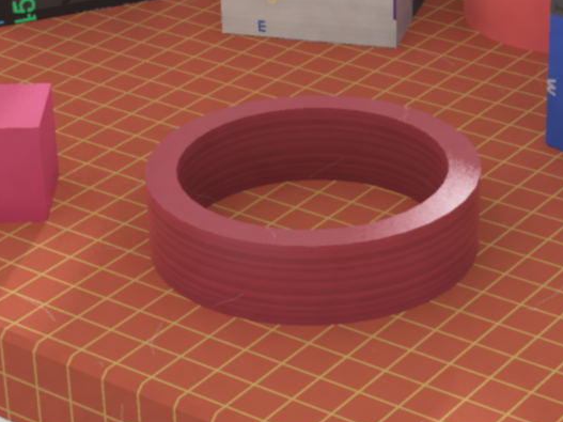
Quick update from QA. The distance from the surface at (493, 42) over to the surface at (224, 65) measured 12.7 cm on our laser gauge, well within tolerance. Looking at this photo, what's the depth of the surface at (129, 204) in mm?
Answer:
Around 793 mm.
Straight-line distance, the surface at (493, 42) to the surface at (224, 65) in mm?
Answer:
127 mm.
